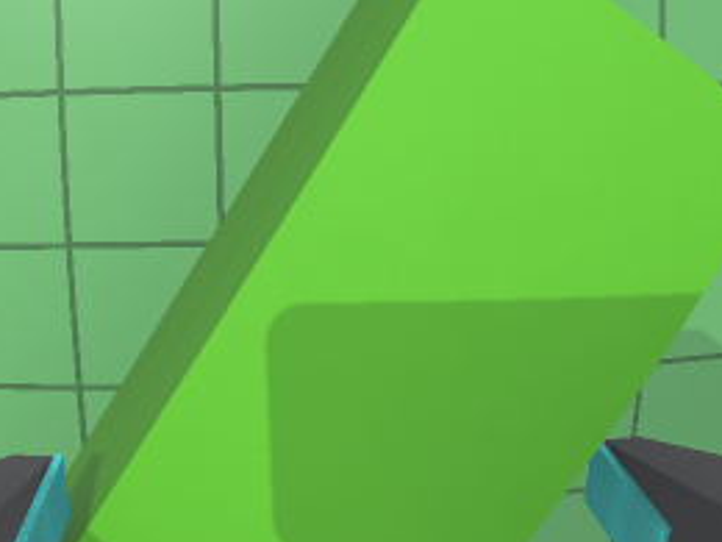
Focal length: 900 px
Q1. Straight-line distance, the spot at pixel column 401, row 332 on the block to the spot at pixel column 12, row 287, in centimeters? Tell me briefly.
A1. Estimated: 9.2 cm.

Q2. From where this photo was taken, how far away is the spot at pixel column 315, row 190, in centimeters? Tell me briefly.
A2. Somewhere near 10.4 cm.

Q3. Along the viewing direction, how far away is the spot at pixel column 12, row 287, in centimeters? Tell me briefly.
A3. About 16.7 cm.

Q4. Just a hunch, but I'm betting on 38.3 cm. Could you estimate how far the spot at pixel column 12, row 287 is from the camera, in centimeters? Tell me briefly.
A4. 16.7 cm from the camera.

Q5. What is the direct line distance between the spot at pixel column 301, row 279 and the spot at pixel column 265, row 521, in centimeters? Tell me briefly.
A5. It's about 3.3 cm.

